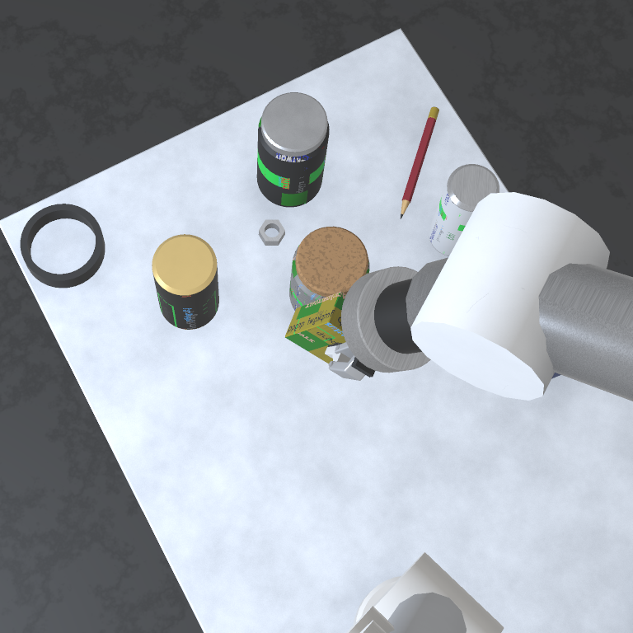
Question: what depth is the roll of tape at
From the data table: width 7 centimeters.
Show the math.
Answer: Physical size = 7.0 cm (from the question)
Edge pixels: (24, 258), (101, 233)
Size in the image = sqrt((101 - 24)**2 + (258 - 233)**2) = 81 px
Focal length ~ 1200 px
Depth = focal length * physical size / size in the image = 1200 * 7.0 / 81 = 103.7 cm
